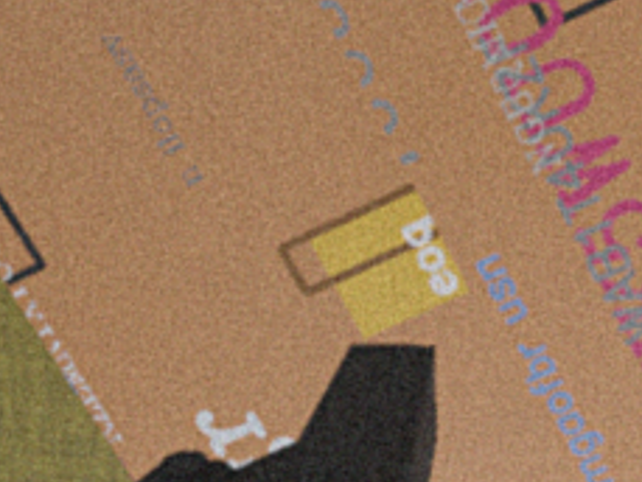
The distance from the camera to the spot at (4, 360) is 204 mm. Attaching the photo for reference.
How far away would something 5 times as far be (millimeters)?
1020 mm

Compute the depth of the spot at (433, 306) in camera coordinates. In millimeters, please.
~170 mm

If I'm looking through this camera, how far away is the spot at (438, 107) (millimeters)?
~161 mm

